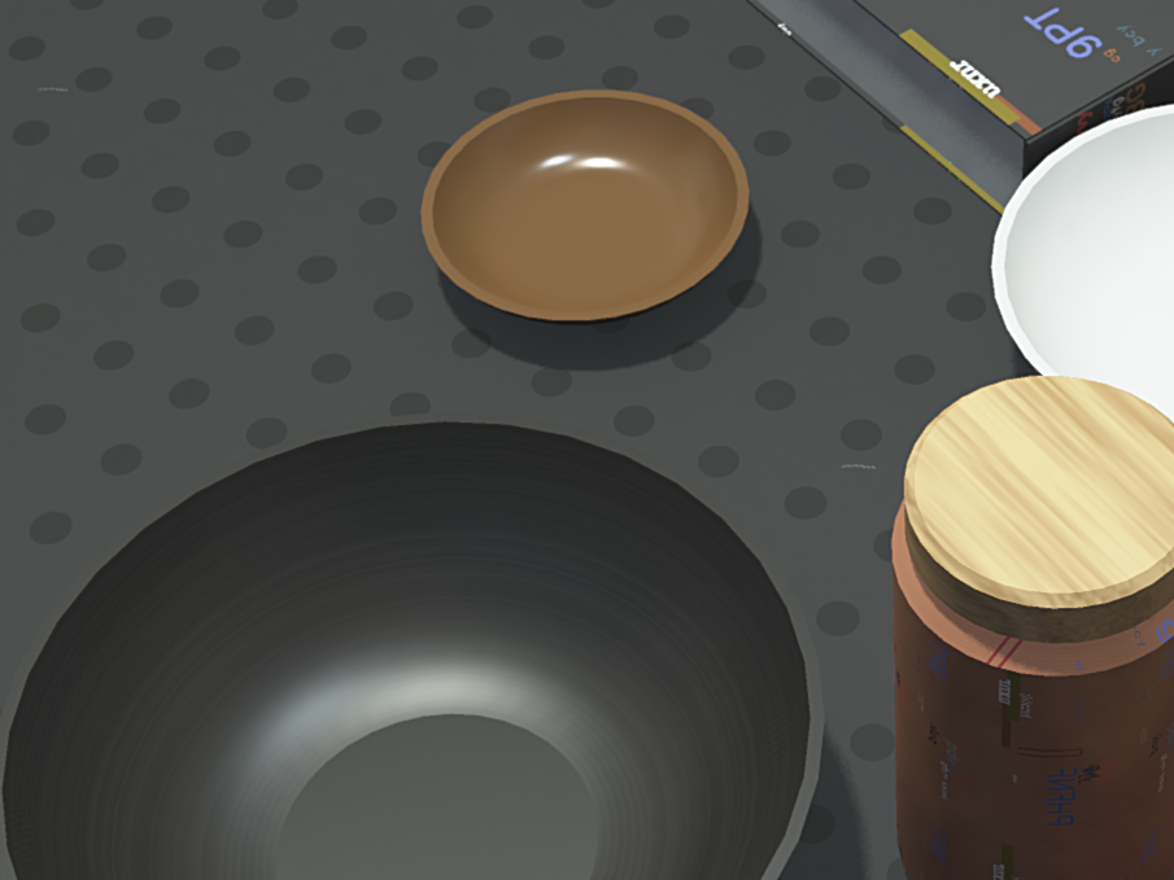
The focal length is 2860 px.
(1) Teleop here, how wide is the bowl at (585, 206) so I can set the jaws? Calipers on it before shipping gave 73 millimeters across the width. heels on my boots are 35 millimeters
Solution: 73 millimeters
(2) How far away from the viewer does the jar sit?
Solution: 454 millimeters
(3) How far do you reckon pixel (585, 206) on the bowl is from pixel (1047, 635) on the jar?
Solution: 236 millimeters
